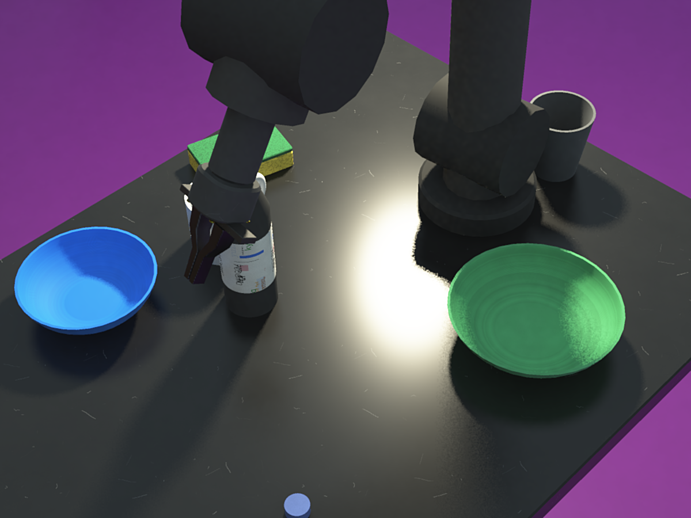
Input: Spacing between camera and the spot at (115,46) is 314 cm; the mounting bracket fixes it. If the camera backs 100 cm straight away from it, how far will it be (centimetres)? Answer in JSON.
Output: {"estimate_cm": 414}
